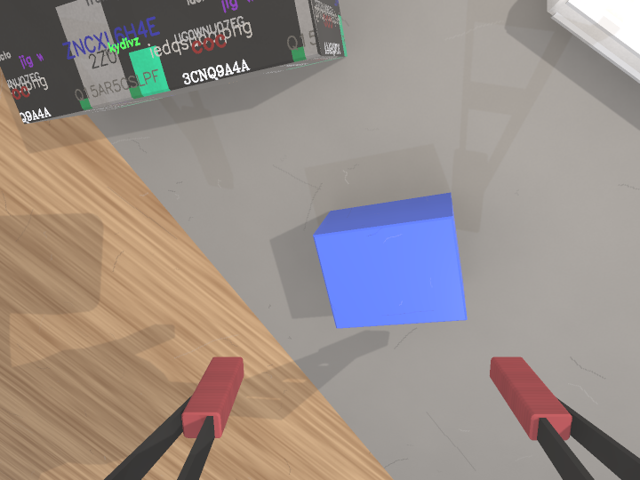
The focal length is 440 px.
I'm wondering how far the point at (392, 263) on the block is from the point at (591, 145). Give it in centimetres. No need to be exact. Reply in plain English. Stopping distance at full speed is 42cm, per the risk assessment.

The Euclidean distance from the point at (392, 263) on the block to the point at (591, 145) measures 8cm.

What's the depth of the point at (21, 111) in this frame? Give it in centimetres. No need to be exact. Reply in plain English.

Relative to the camera, the point at (21, 111) sits at a depth of 16cm.

